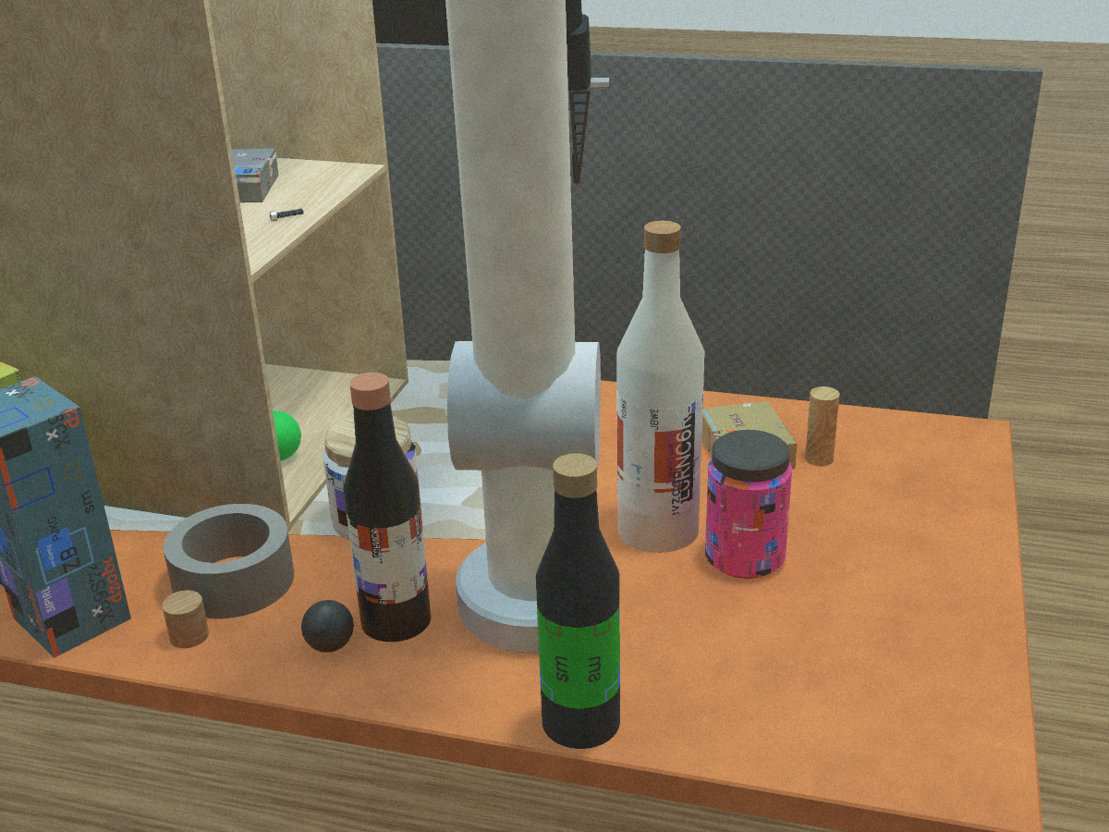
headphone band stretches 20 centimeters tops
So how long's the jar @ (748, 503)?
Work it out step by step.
Distance from the camera ≈ 112.1 cm
Endpoints: (745, 578), (751, 430)
Span in pixels = √((751 − 745)² + (578 − 430)²) = 148 px
Focal length ≈ 1280 px
Real span = distance from the camera × span in pixels ÷ focal length = 112.1 × 148 ÷ 1280 = 13.0 cm
